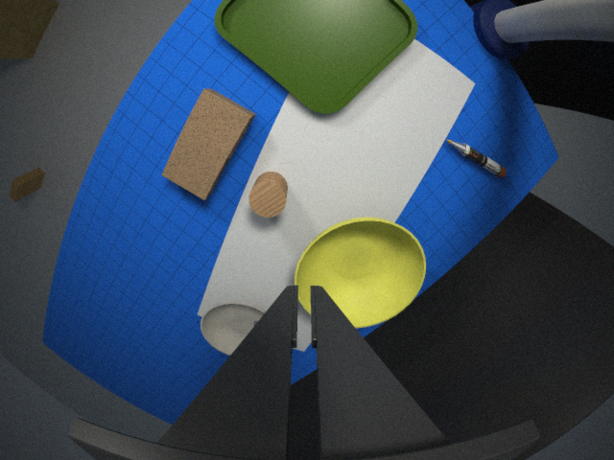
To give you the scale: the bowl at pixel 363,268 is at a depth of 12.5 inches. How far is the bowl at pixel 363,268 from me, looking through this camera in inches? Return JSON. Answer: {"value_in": 12.5}
